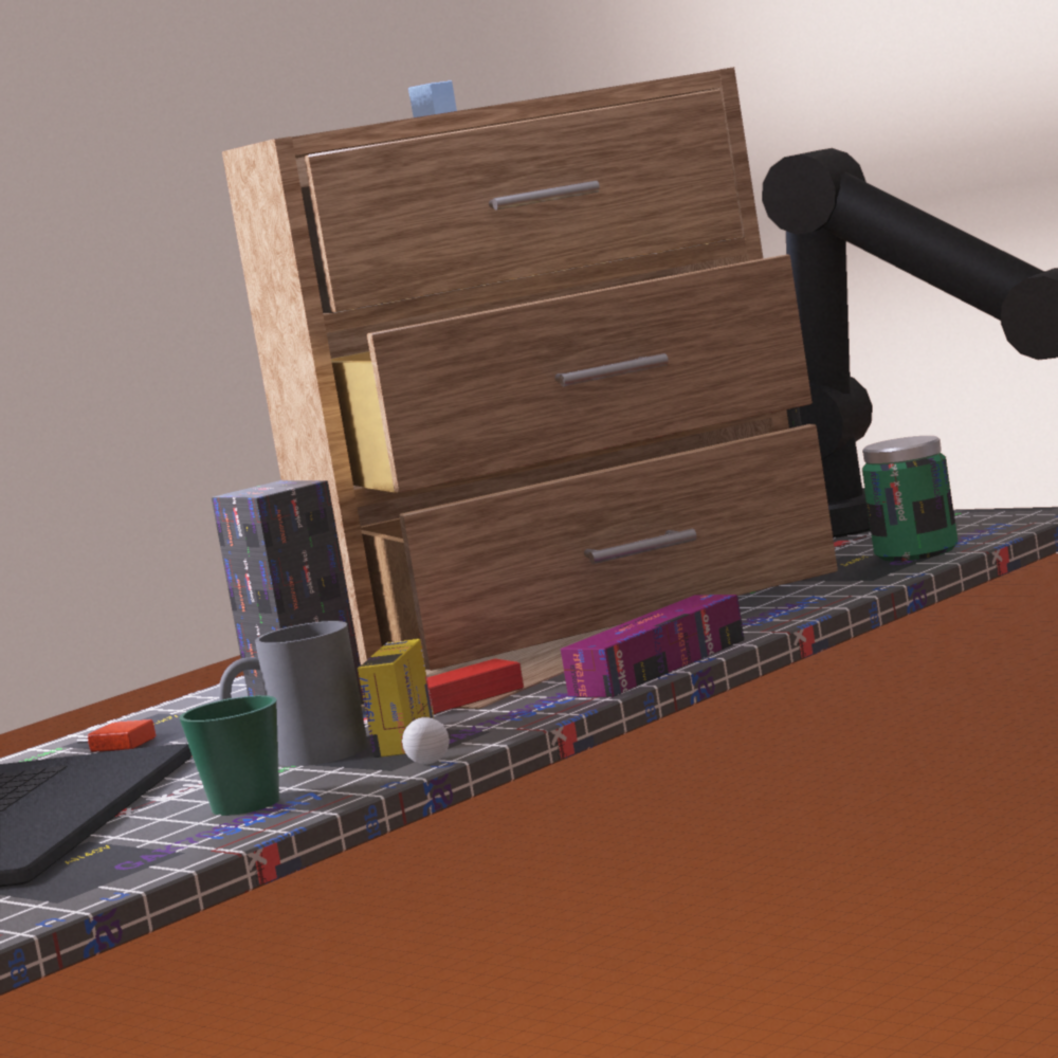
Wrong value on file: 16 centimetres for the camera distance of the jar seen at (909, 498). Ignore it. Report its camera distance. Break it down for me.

Actual size ≈ 11.8 cm
Edges: (900, 438), (917, 559)
Size in the image = √((917 - 900)² + (559 - 438)²) = 122 px
Focal length ≈ 2520 px
Depth = focal length · actual size / size in the image = 2520 · 11.8 / 122 = 243.7 cm
